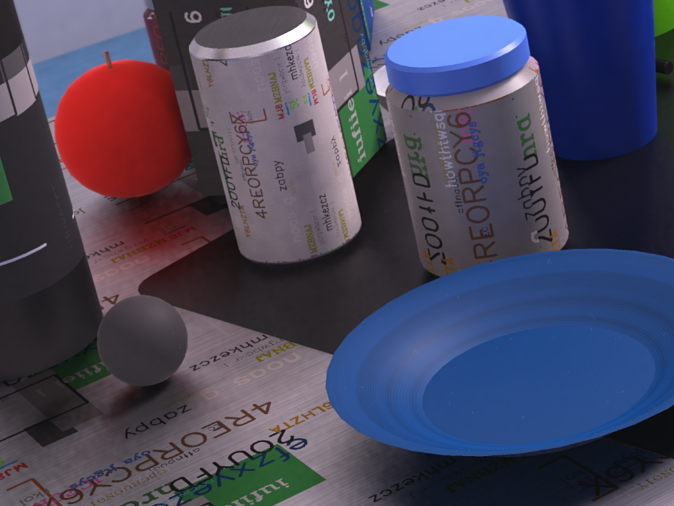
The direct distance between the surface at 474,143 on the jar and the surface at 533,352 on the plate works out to 11 cm.
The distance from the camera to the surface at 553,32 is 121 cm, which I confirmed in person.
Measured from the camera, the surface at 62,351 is 115 cm away.
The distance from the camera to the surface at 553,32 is 121 cm.
